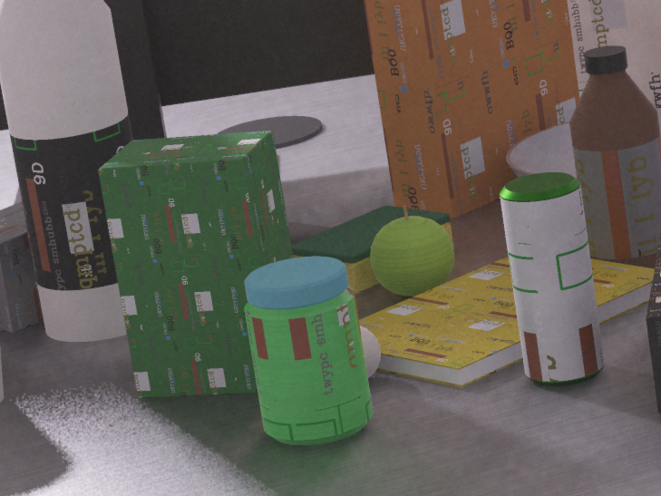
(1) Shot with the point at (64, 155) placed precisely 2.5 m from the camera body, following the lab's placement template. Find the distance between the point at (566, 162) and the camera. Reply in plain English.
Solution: The depth is 2.73 m.
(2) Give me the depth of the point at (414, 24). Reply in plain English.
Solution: Depth: 2.67 m.
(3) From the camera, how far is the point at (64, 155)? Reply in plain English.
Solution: That's 2.5 m.
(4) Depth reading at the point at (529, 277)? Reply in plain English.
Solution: It's 2.27 m away.
